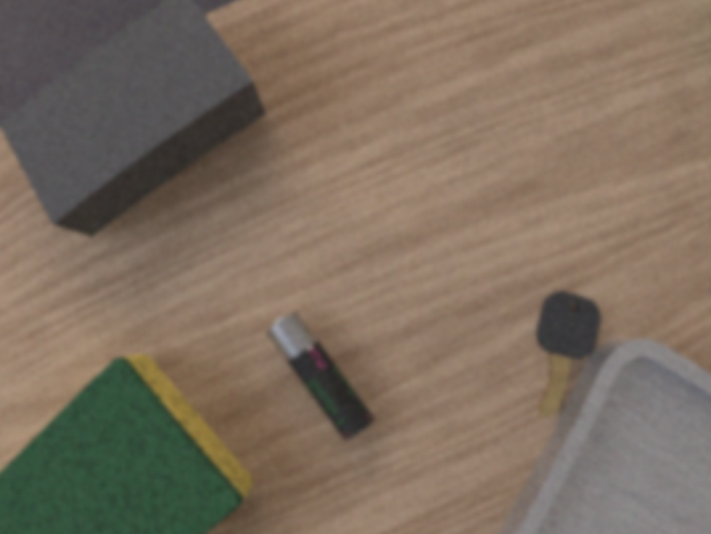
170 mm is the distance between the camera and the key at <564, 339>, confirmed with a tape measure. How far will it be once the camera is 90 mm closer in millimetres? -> 80
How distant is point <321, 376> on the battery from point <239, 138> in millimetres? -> 75
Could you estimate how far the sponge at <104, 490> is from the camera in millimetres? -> 145
